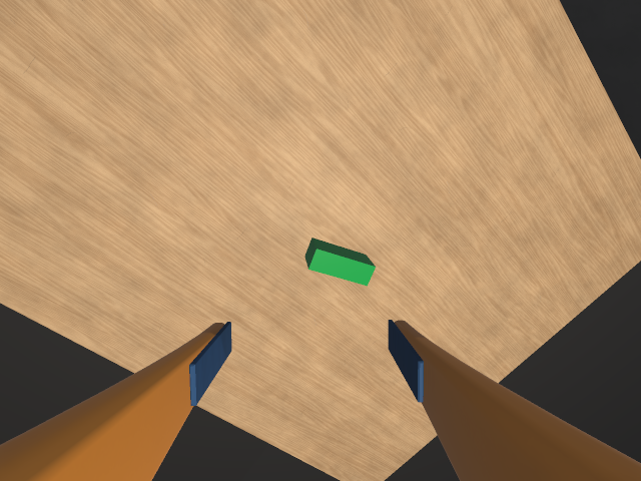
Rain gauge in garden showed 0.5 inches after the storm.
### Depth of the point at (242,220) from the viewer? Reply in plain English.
Relative to the camera, the point at (242,220) sits at a depth of 15.8 inches.

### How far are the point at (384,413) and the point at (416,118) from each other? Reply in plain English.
The vector from the point at (384,413) to the point at (416,118) has a length of 19.6 inches.

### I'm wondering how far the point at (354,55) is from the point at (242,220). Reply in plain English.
The point at (242,220) and the point at (354,55) are 9.5 inches apart.

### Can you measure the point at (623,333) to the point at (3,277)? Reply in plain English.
The direct distance between the point at (623,333) and the point at (3,277) works out to 87.1 inches.

